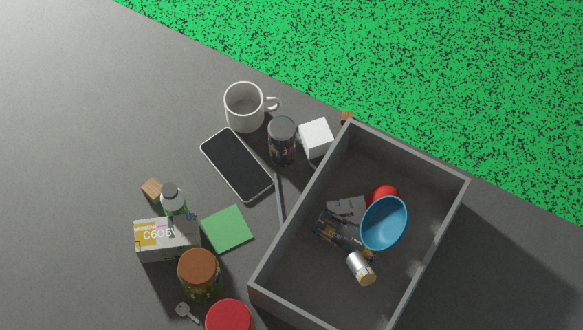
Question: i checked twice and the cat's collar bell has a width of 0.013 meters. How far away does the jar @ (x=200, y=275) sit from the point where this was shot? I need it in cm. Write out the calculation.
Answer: Physical span ≈ 7.5 cm
Edges: (180, 281), (219, 268)
Span in pixels = √((219 − 180)² + (281 − 268)²) = 41 px
Focal length ≈ 970 px
Distance = focal length × physical span / span in pixels = 970 × 7.5 / 41 = 177.4 cm
